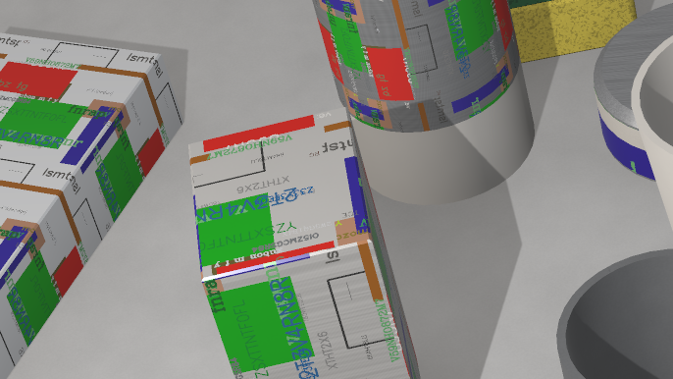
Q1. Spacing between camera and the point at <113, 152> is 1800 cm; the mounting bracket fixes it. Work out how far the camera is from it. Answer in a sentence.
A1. I think there's been a mix-up: it looks like 103.2 cm, not 1800 cm.

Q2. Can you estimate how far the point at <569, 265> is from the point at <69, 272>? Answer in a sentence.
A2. The distance is about 20.9 cm.

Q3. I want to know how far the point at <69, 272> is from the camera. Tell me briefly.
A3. Estimated at 101.4 cm.

